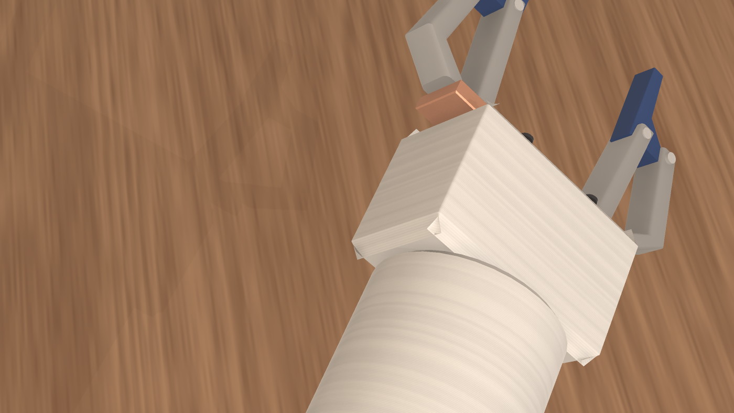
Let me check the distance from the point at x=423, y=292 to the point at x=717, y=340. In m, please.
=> 0.314 m.
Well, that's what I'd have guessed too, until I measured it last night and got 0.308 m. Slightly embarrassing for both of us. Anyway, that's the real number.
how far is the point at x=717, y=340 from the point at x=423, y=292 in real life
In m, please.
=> 0.308 m.
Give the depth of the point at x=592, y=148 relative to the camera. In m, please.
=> 0.747 m.
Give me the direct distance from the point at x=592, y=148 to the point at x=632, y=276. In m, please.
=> 0.081 m.
